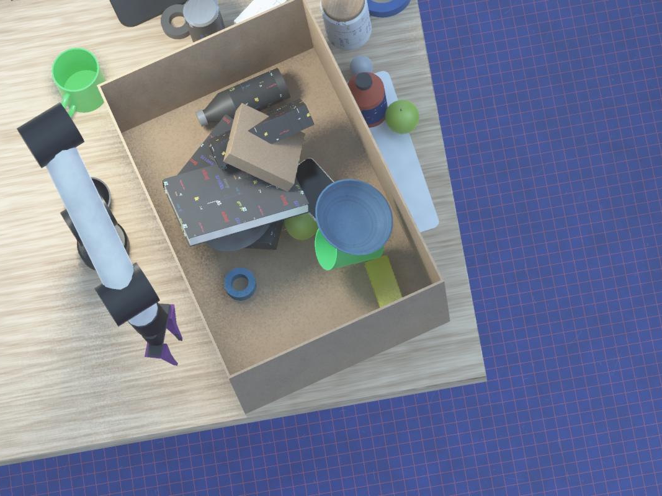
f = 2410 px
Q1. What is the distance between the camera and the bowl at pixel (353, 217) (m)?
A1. About 4.2 m.

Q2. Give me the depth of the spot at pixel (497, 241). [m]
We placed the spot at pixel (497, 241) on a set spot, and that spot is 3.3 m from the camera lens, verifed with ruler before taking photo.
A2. 3.3 m.

